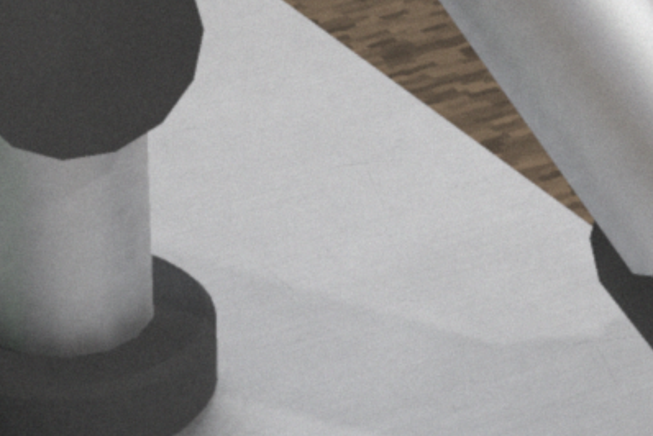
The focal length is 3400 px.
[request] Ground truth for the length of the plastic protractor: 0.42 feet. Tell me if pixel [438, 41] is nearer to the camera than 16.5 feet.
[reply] yep
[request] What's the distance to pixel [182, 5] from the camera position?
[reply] 4.1 feet
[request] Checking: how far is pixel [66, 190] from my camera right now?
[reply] 4.2 feet
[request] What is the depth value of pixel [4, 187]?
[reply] 4.2 feet
